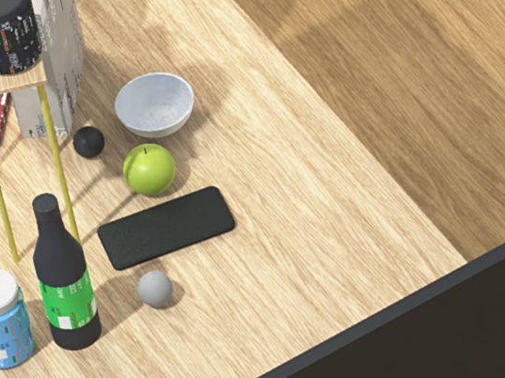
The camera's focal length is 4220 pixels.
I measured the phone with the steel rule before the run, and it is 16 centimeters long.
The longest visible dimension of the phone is 16 centimeters.
